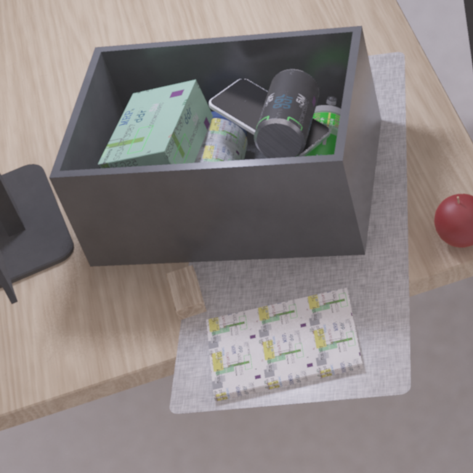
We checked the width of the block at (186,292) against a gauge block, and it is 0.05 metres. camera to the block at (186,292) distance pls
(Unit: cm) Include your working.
True size = 5.0 cm (from the question)
Edges: (172, 296), (200, 288)
Size in the image = √((200 - 172)² + (296 - 288)²) = 29 px
Focal length ≈ 1330 px
Depth = focal length × true size / size in the image = 1330 × 5.0 / 29 = 229.3 cm
